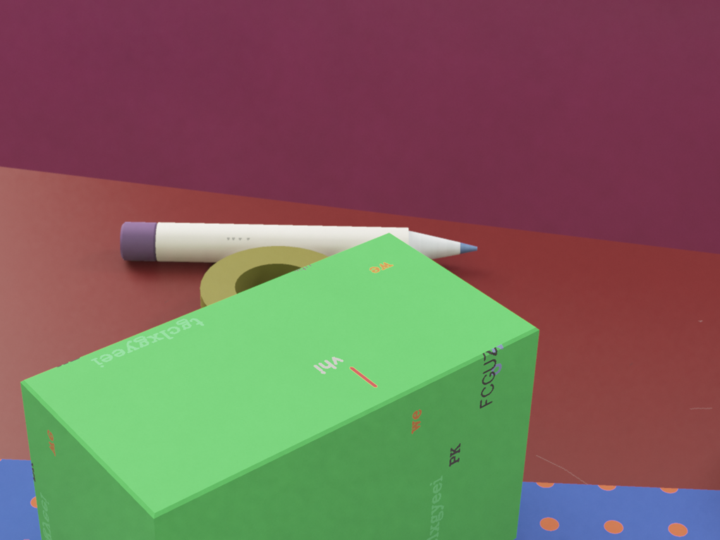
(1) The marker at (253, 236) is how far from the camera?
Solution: Approx. 57.8 centimetres
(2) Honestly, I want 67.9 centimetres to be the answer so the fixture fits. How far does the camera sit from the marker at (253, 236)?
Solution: Approx. 57.8 centimetres
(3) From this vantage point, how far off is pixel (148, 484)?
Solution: Approx. 34.4 centimetres
